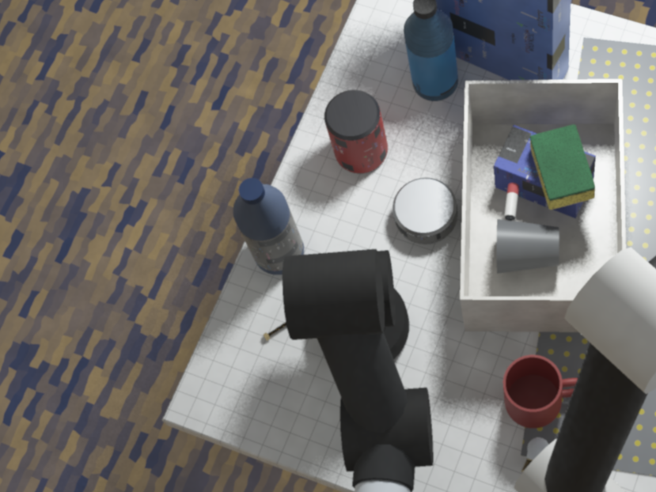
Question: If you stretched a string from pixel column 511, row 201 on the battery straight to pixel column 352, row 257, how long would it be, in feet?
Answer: 1.2 ft

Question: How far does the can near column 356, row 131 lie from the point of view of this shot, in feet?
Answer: 6.1 ft

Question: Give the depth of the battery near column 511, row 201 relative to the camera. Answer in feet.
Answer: 6.1 ft

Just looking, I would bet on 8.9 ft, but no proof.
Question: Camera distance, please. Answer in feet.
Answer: 6.1 ft

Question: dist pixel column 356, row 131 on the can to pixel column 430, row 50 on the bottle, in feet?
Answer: 0.5 ft

